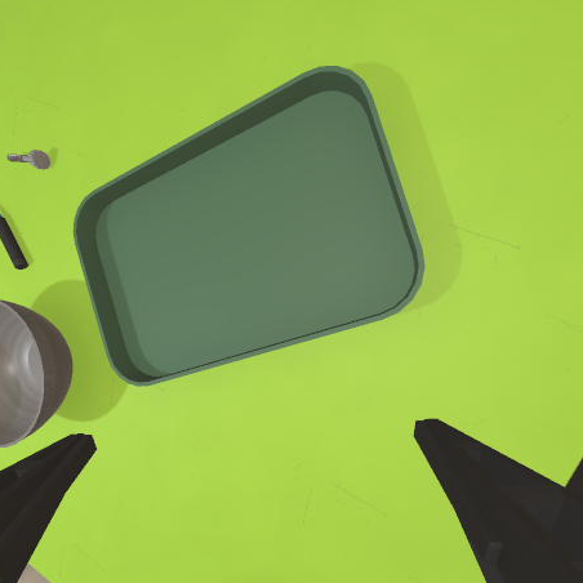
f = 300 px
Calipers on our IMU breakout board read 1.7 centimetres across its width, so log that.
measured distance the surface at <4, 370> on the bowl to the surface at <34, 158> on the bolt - 24.8 centimetres
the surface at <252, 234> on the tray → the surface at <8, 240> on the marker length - 30.6 centimetres
